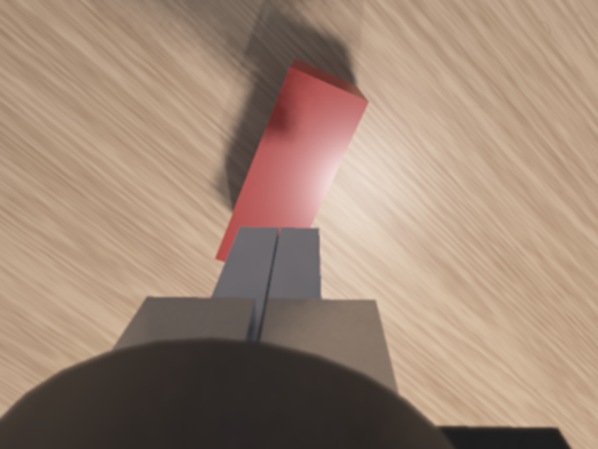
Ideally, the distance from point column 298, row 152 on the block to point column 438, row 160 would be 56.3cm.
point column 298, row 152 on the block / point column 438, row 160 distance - 9.7cm.
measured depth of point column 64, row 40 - 23.2cm.
